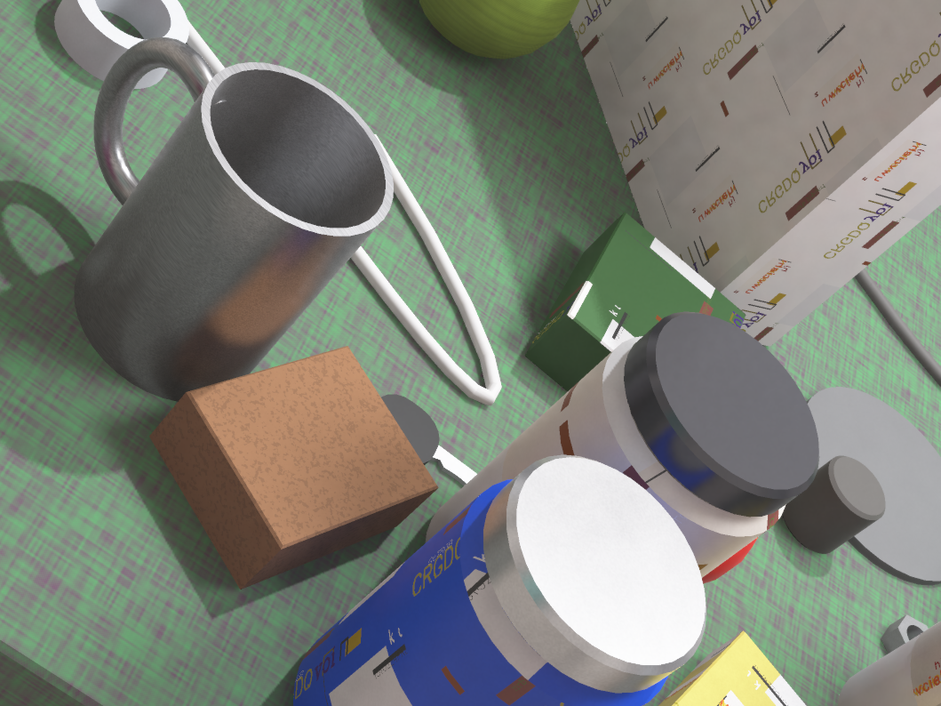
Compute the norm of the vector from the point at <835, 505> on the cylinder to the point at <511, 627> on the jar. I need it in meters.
0.29

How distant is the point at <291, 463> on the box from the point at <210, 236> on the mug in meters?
0.079

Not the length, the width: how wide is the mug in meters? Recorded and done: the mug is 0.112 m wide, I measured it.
0.112

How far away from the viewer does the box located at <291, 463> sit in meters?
0.564

